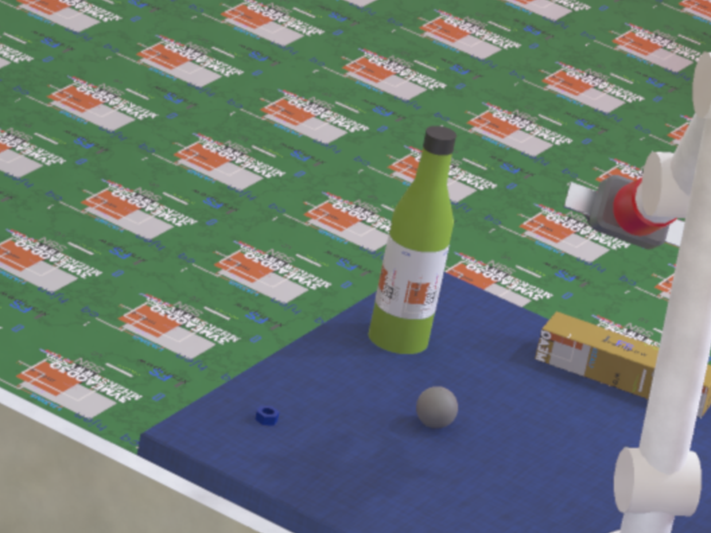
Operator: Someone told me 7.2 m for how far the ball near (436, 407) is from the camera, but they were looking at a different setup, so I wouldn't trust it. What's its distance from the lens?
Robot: 3.9 m from the camera.
